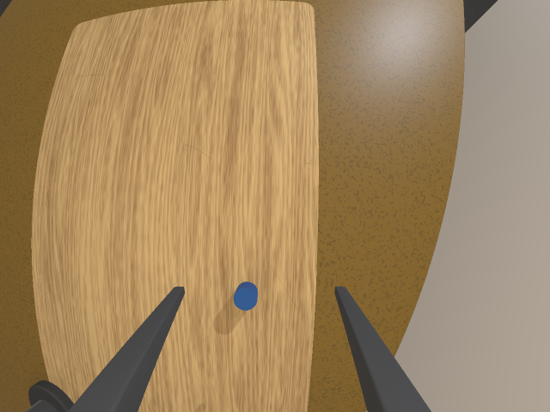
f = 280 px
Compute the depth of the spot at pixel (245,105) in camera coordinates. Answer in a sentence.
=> The distance from the camera to the spot at pixel (245,105) is 28.7 centimeters.
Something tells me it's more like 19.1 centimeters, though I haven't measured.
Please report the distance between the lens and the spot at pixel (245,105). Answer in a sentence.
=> The distance between the lens and the spot at pixel (245,105) is 28.7 centimeters.
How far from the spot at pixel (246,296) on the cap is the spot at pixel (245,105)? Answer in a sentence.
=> Between the spot at pixel (246,296) on the cap and the spot at pixel (245,105), the distance is 19.5 centimeters.
